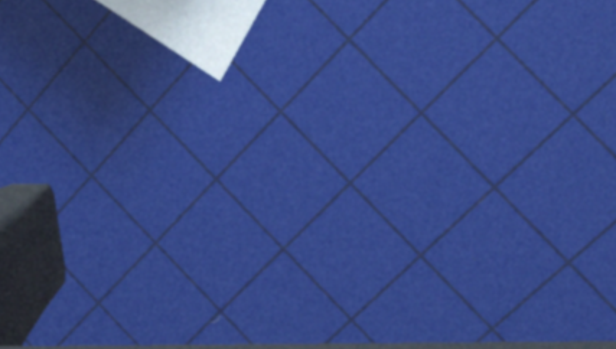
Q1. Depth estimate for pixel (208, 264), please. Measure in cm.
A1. Around 24.8 cm.

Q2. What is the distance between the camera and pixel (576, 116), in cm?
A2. I'd estimate 21.2 cm.

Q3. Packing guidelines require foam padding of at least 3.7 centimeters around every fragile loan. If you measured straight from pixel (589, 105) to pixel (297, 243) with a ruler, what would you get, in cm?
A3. I get 9.3 cm.

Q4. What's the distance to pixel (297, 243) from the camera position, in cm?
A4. 23.9 cm from the camera.

